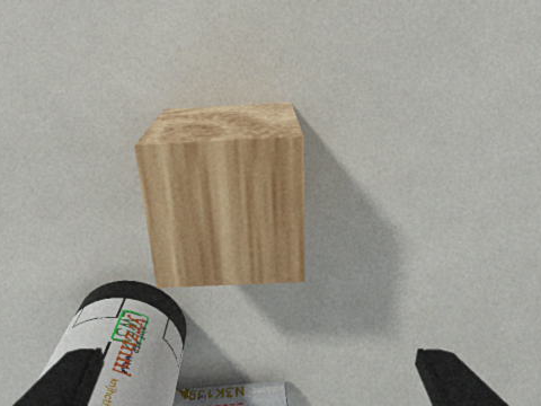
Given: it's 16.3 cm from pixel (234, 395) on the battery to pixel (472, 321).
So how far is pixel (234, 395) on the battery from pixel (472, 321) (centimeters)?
16.3
